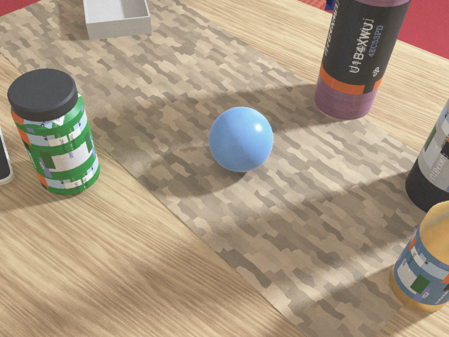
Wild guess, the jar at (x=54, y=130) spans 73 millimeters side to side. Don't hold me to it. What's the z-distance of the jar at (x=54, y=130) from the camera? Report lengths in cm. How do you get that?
Physical size ≈ 6.4 cm
Endpoints: (24, 144), (87, 117)
Apparent size = √((87 − 24)² + (144 − 117)²) = 69 px
Focal length ≈ 470 px
Distance = focal length × physical size ÷ apparent size = 470 × 6.4 ÷ 69 = 43.6 cm
